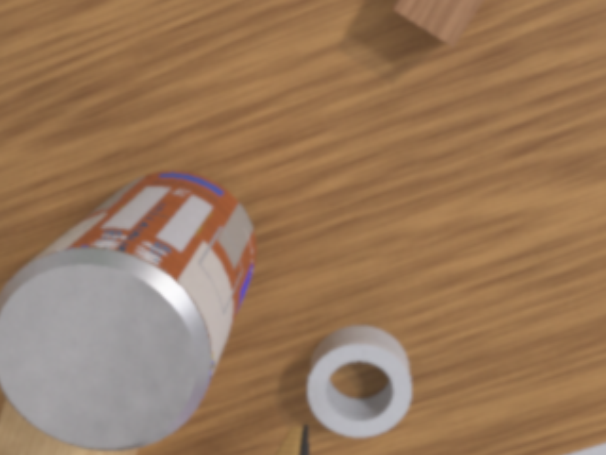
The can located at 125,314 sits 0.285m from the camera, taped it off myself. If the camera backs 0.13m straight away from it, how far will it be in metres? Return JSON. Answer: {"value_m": 0.415}
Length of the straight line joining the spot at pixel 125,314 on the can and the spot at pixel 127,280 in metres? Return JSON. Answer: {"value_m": 0.015}
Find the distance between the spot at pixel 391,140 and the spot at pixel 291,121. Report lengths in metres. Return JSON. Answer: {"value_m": 0.058}
